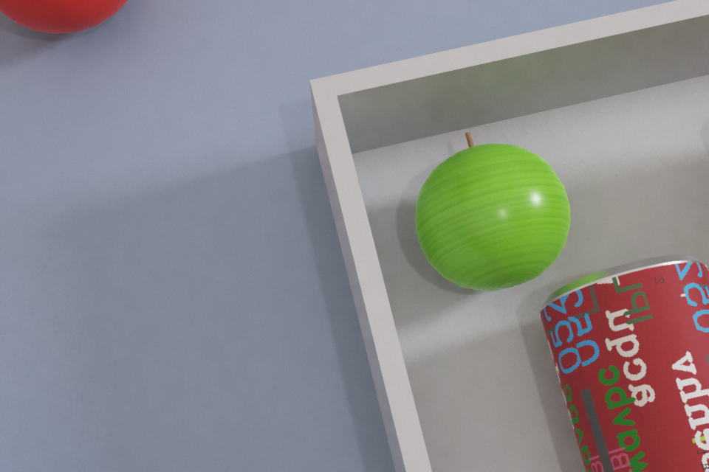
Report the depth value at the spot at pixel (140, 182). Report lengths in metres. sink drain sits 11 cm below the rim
0.557
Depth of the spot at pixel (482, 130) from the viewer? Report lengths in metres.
0.561
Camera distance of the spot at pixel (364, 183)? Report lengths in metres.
0.553
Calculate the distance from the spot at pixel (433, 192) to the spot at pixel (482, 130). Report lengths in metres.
0.081
